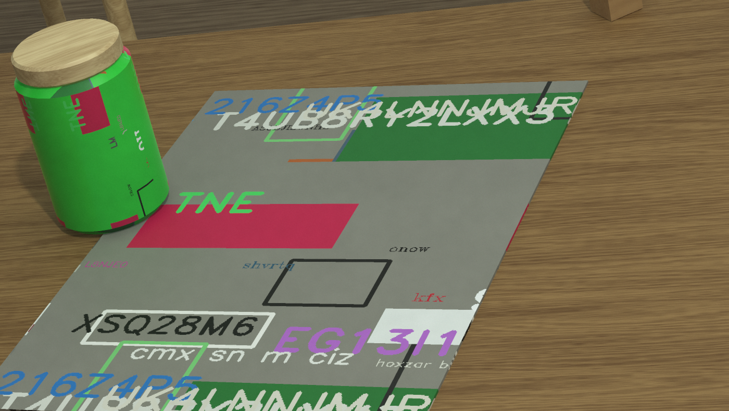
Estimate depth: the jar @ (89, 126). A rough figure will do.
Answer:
52 inches
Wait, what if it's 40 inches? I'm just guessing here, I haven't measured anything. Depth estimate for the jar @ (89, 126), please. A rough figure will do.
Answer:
52 inches
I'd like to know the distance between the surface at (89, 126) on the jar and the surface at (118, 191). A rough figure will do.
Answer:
2 inches
